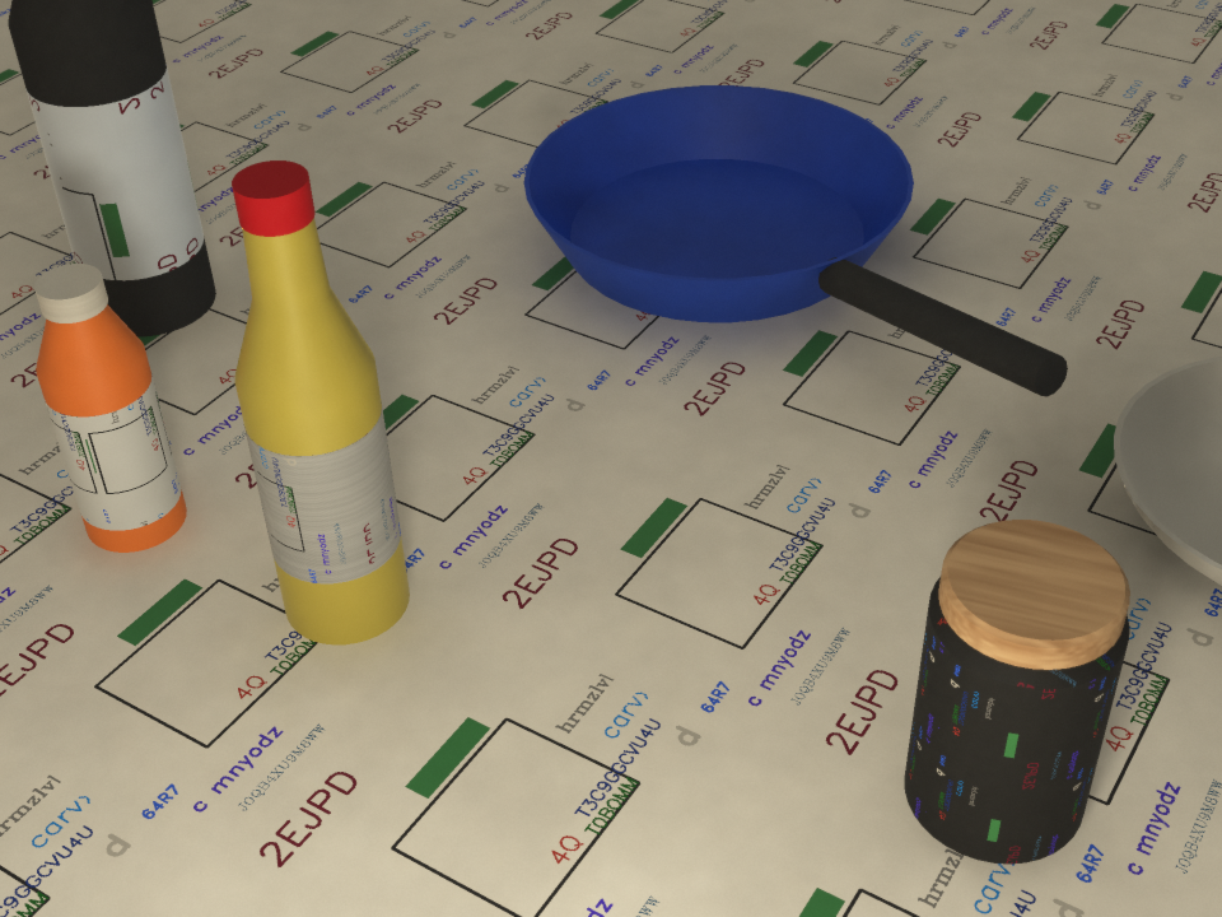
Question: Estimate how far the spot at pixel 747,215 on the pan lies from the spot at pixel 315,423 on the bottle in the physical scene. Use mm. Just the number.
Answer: 443

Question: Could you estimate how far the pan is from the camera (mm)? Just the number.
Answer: 1030

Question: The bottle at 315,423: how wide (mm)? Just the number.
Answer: 57

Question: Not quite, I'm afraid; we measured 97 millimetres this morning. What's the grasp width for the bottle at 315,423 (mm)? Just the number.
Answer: 97

